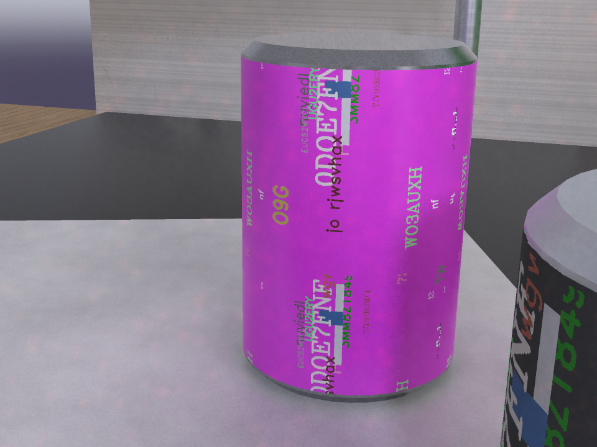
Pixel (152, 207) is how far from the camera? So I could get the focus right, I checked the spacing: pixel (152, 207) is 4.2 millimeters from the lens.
Roughly 490 millimeters. The 4.2 millimeters figure must have the wrong number or unit.
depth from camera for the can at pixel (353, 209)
The depth is 229 millimeters.
